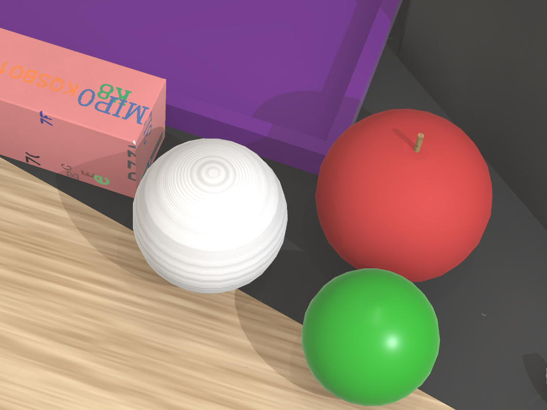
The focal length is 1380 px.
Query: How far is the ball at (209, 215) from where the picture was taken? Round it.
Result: ~56 centimeters
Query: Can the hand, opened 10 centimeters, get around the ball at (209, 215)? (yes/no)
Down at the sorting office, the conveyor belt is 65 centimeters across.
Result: Yes
